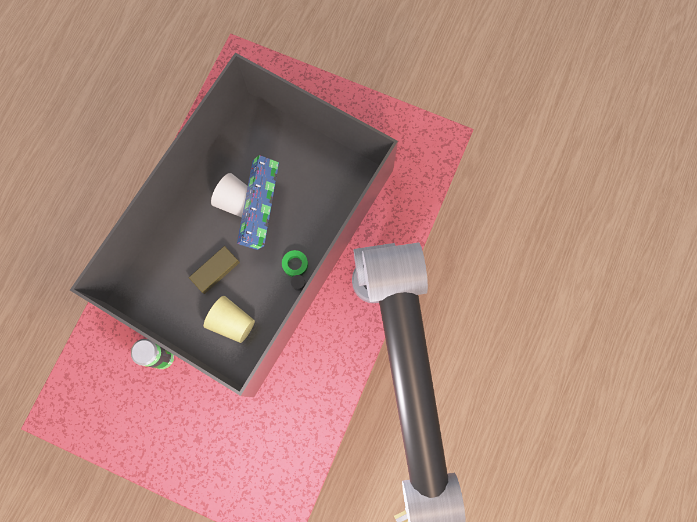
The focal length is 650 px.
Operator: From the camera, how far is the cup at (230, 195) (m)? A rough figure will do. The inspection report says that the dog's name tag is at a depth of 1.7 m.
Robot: 1.4 m
